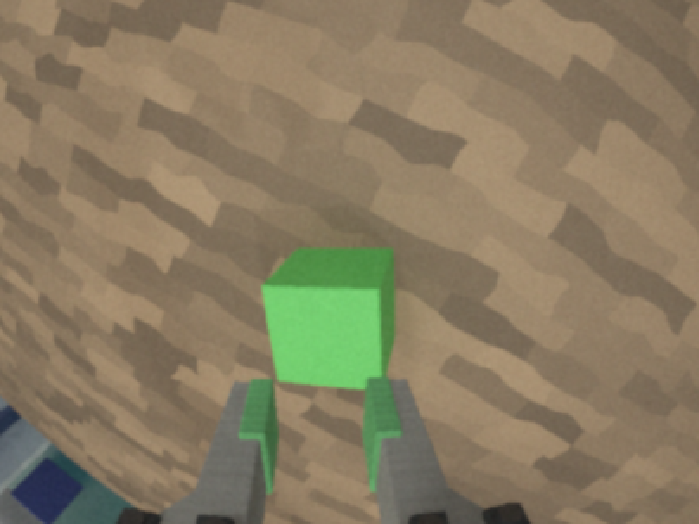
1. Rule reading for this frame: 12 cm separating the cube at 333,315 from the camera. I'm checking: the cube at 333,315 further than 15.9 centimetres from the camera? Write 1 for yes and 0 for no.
0
